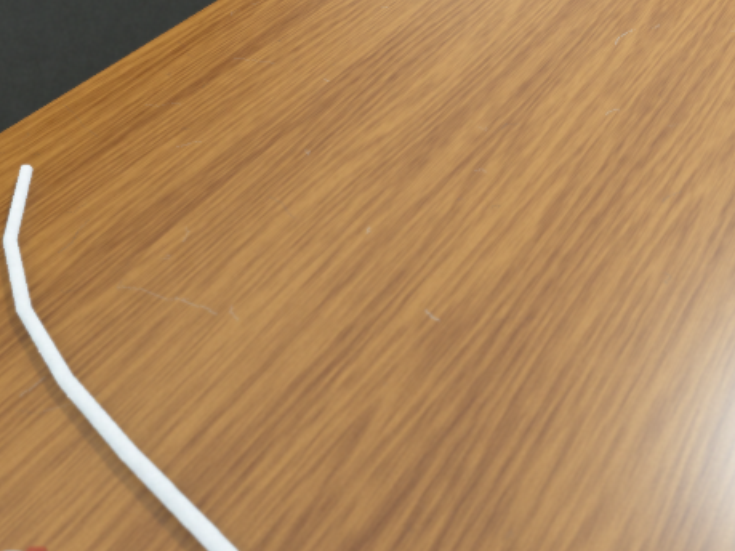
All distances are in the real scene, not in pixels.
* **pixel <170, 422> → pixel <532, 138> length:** 151 mm.
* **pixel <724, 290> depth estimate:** 232 mm.
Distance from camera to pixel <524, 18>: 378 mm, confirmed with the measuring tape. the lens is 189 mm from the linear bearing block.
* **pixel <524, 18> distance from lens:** 378 mm.
